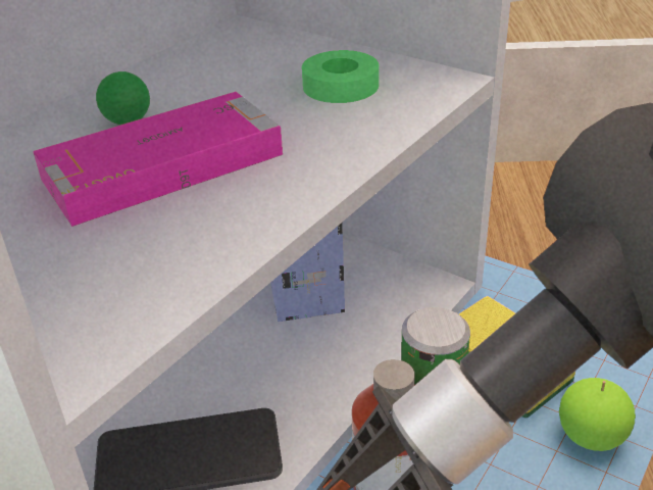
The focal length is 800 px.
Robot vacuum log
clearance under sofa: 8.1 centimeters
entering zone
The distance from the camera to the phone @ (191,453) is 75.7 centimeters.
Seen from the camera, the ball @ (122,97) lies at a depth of 71.6 centimeters.
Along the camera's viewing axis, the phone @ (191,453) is 75.7 centimeters out.
